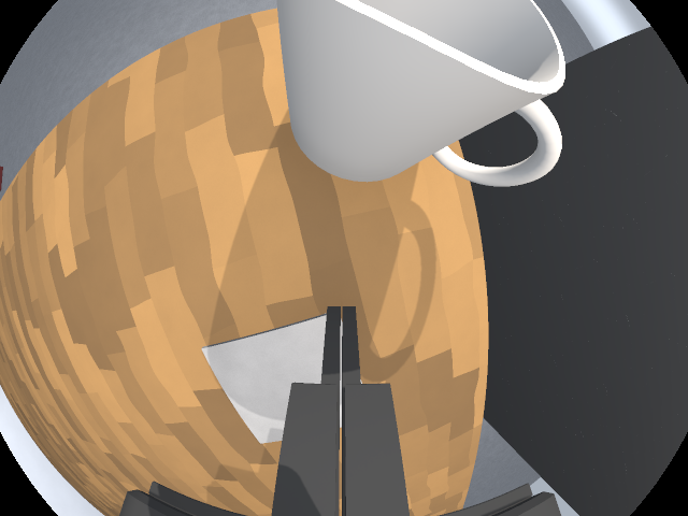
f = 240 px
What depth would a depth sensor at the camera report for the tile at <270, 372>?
About 14 centimeters
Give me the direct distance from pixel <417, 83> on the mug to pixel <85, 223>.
About 23 centimeters
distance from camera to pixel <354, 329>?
About 12 centimeters
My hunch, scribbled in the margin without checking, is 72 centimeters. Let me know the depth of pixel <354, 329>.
About 12 centimeters
